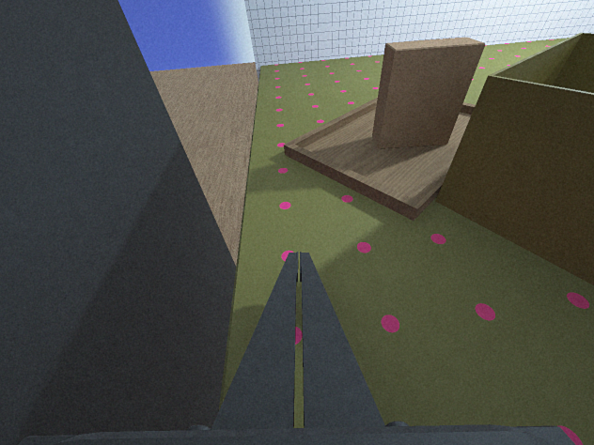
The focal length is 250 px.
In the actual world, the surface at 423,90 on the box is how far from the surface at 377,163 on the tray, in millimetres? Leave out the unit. 71
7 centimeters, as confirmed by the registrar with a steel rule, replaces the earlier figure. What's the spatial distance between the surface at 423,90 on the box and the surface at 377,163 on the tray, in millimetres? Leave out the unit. 70
